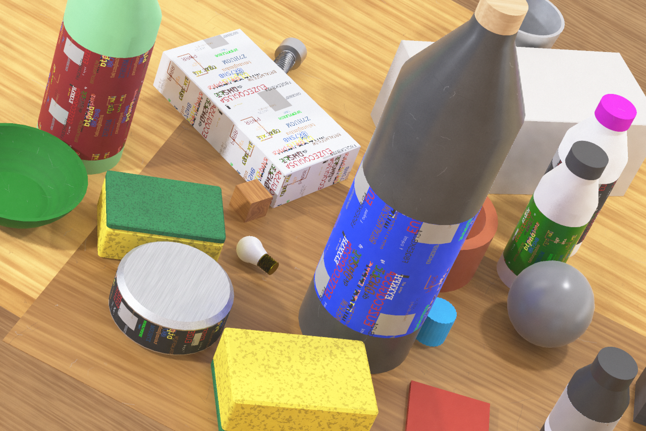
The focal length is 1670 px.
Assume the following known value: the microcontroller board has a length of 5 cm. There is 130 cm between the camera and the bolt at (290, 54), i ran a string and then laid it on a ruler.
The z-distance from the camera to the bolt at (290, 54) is 130 cm.
